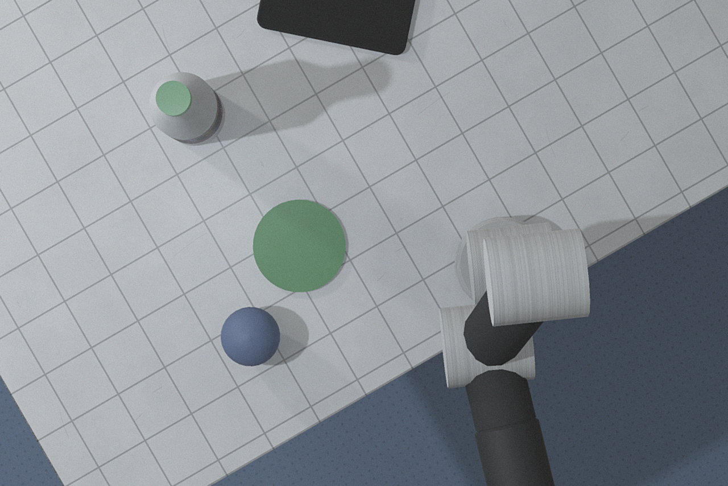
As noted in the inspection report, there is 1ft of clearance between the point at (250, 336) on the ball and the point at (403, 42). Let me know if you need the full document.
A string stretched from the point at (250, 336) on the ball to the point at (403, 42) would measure 1ft.
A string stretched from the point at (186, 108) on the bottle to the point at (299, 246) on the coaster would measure 0.8ft.
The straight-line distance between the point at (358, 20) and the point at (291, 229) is 0.7ft.
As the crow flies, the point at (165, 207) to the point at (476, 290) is 1.1ft.
